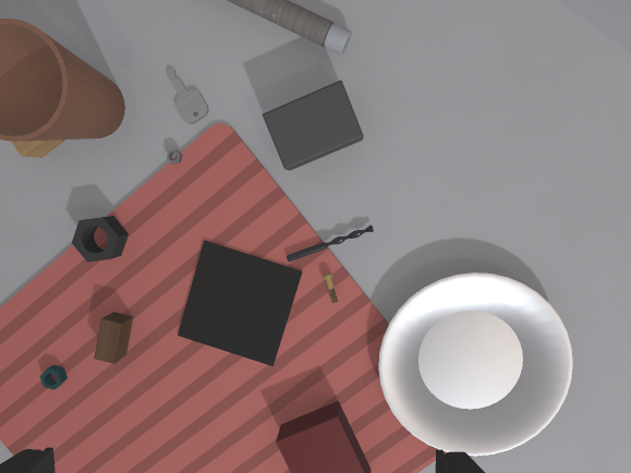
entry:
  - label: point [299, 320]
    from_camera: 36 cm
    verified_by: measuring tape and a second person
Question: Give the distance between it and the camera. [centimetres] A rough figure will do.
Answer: 36 cm.

